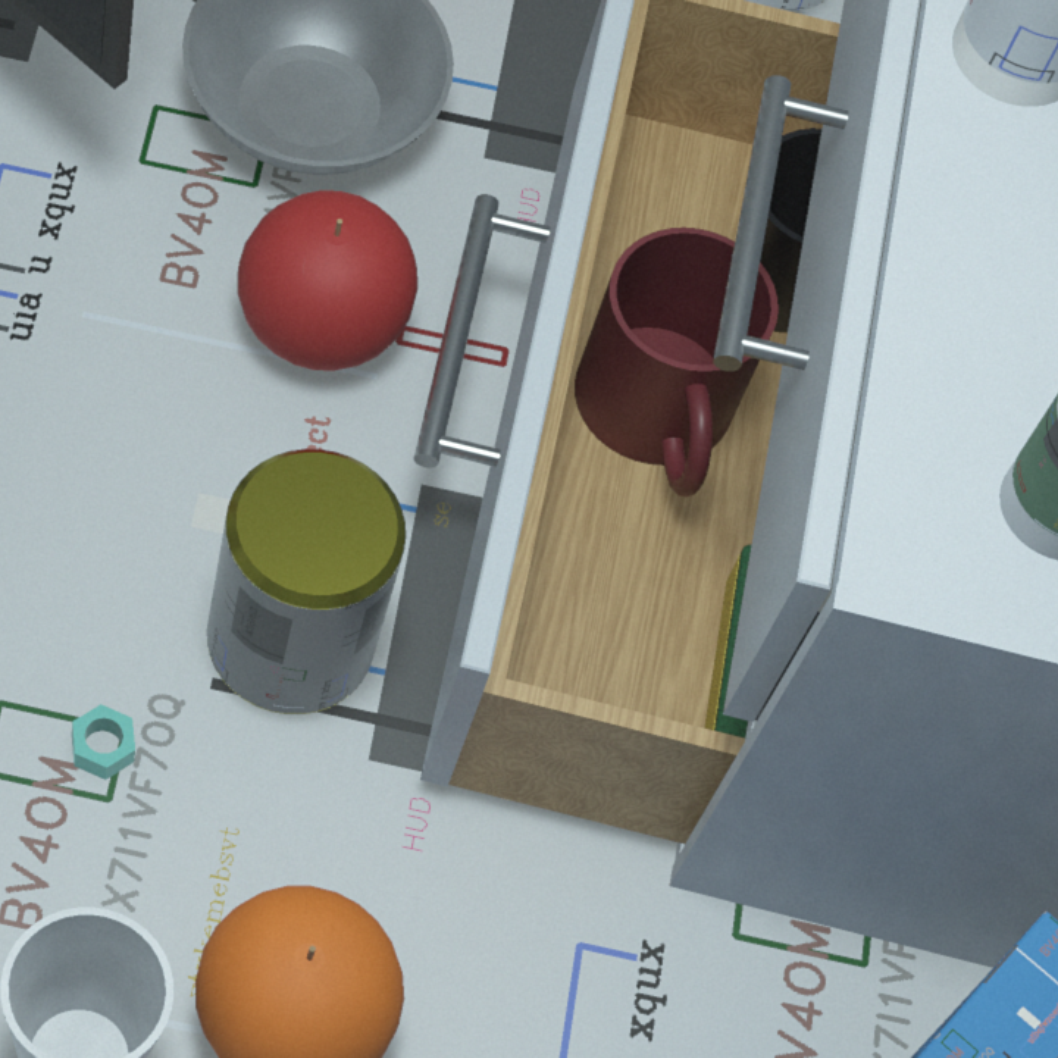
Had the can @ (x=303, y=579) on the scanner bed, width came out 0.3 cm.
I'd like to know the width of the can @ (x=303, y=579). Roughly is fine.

That 0.3 cm doesn't fit this picture. I'd estimate 7 cm.

